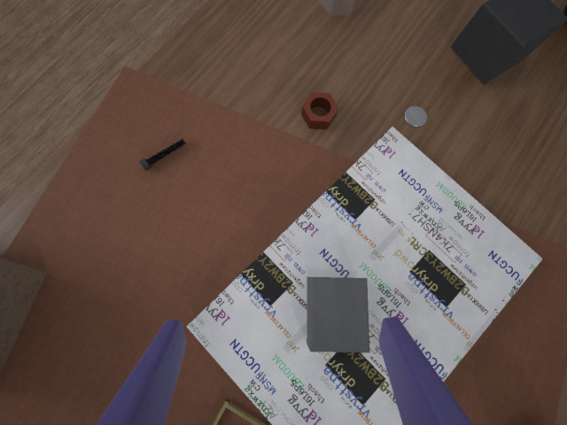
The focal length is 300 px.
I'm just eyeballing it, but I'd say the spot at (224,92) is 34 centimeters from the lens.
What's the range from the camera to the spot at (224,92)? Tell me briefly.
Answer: The spot at (224,92) sits about 25.6 centimeters away.
